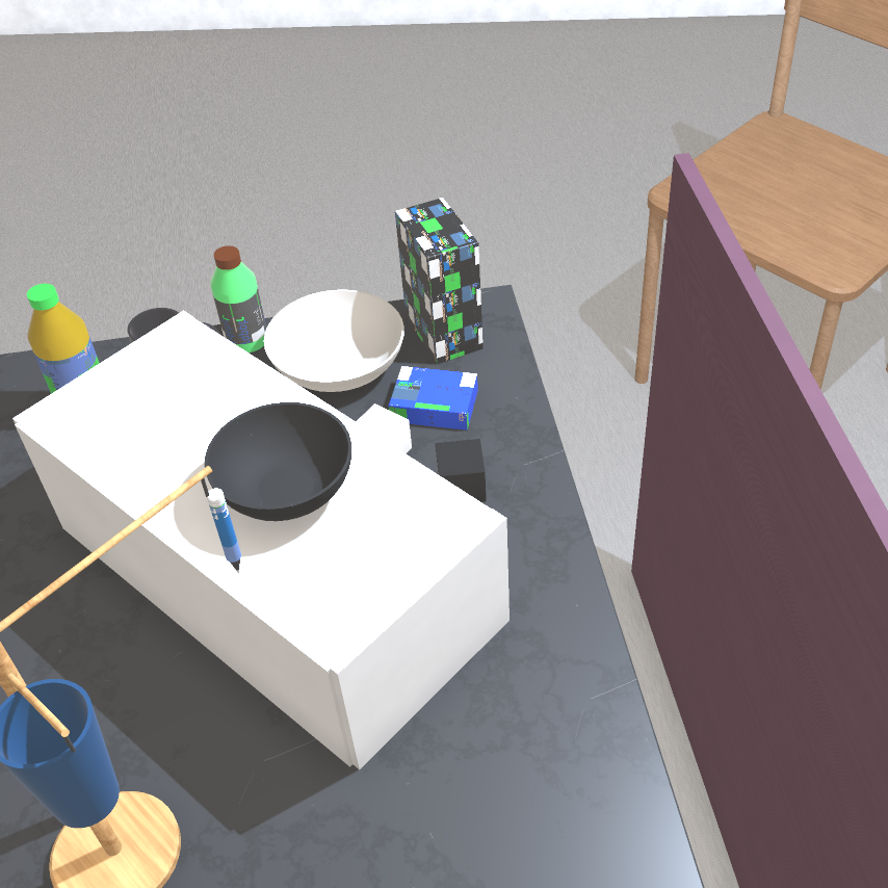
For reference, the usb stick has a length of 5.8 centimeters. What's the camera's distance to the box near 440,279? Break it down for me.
Physical span ~ 19.4 cm
Opposite edges: (433, 199), (450, 359)
Apparent span = sqrt((450 - 433)**2 + (359 - 199)**2) = 161 px
Focal length ~ 1150 px
Depth = focal length * physical span / apparent span = 1150 * 19.4 / 161 = 138.6 cm
